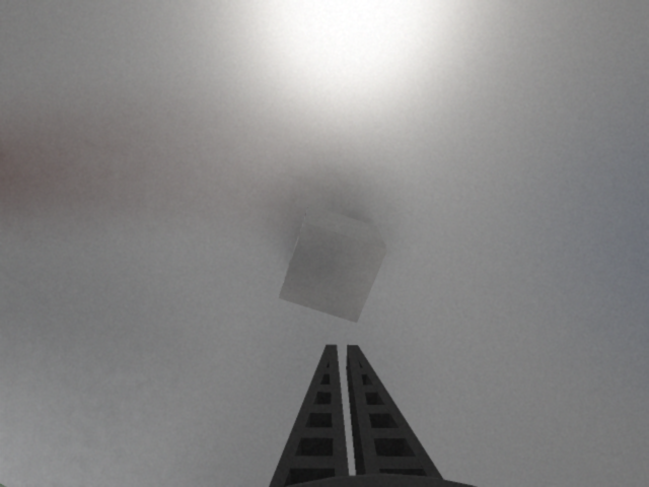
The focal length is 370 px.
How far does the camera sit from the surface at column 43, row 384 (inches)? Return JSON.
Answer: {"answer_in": 9.4}
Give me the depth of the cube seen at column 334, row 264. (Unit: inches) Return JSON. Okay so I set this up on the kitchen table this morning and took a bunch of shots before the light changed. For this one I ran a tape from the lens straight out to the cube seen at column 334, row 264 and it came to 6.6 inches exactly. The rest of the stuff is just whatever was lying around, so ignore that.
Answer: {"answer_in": 6.6}
